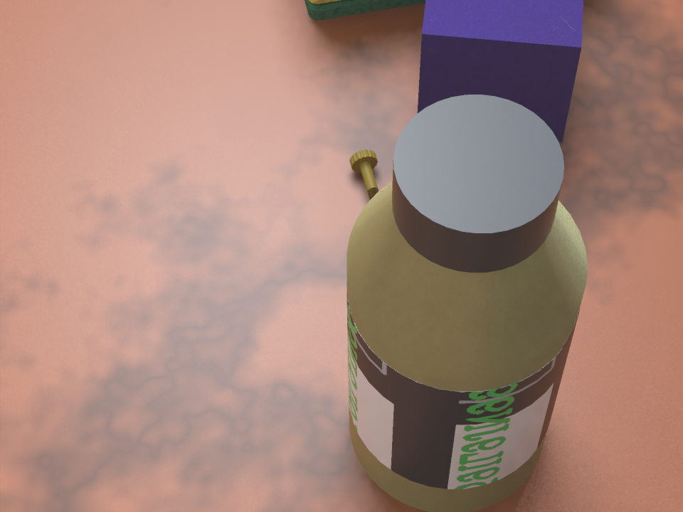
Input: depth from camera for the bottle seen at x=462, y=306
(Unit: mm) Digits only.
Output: 258
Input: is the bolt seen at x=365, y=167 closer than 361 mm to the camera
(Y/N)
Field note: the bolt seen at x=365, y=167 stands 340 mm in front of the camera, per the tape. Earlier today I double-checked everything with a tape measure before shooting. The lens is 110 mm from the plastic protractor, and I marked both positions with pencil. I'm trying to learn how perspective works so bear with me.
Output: Y
